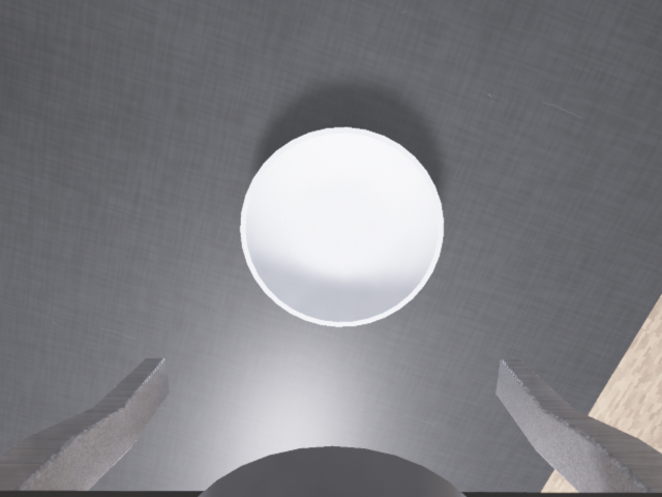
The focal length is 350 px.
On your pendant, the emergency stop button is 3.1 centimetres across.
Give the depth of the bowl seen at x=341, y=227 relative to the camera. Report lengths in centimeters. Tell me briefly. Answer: Estimated at 22.7 centimetres.
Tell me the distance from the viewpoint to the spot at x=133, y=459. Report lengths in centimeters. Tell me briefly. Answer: Close to 28.3 centimetres.
